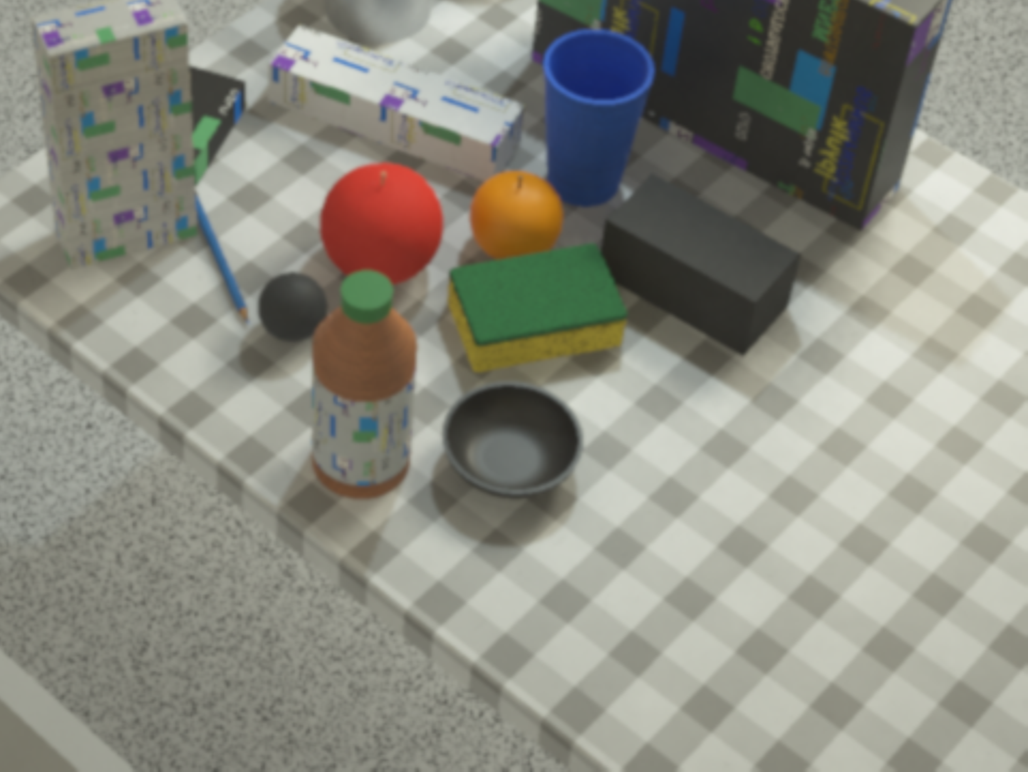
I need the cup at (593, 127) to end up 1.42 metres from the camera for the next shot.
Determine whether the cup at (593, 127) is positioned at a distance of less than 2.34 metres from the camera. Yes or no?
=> Yes.
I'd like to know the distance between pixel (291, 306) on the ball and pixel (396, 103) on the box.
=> ~0.21 metres
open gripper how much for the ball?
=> 0.04 metres or so.
